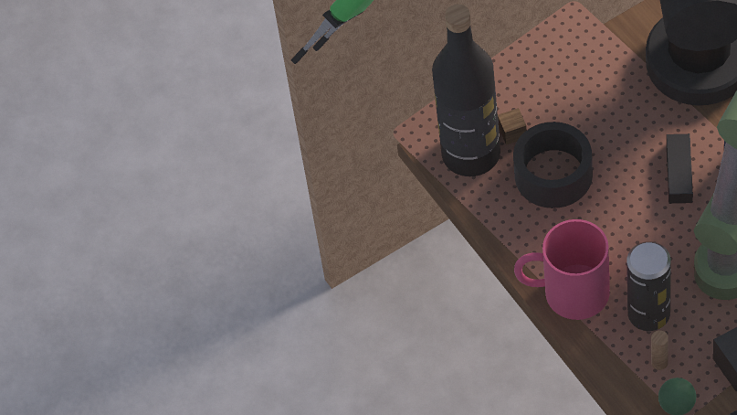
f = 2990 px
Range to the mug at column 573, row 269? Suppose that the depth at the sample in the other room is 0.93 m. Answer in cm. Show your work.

True span ≈ 11.1 cm
Endpoints: (544, 239), (607, 301)
Apparent span = √((607 - 544)² + (301 - 239)²) = 88 px
Distance = focal length · true span / apparent span = 2990 · 11.1 / 88 = 377.1 cm
